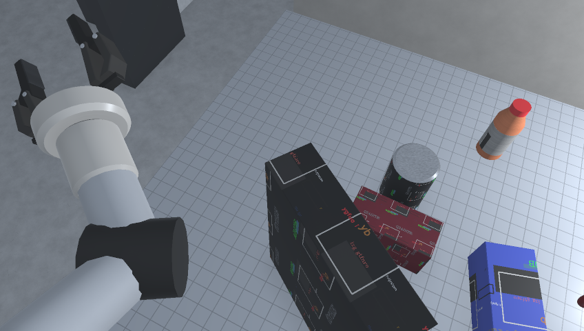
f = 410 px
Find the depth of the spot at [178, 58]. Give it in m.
2.173

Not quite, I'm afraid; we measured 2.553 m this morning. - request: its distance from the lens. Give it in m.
2.553

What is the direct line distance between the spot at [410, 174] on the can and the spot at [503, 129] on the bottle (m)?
0.254

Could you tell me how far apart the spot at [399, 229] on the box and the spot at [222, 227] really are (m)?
0.338

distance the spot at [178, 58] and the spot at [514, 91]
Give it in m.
2.045

